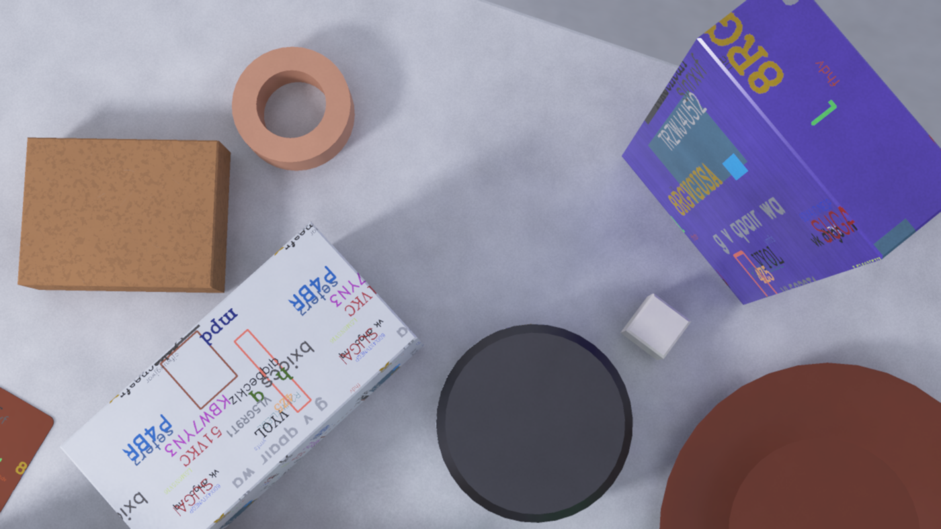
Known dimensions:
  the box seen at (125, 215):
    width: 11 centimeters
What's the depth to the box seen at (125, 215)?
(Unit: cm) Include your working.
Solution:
True size = 11.0 cm (given)
Edges: (22, 213), (227, 216)
Size in the image = sqrt((227 - 22)^2 + (216 - 213)^2) = 205 px
Focal length: about 1080 px
Distance = focal length * true size / size in the image = 1080 * 11.0 / 205 = 58.0 cm
